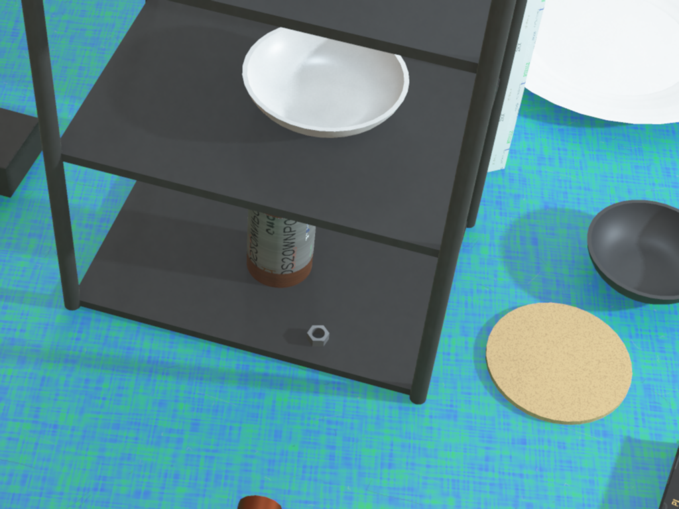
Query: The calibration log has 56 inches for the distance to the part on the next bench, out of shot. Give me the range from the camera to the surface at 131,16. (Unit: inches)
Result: 41.6 inches
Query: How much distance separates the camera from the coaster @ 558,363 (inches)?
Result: 33.2 inches
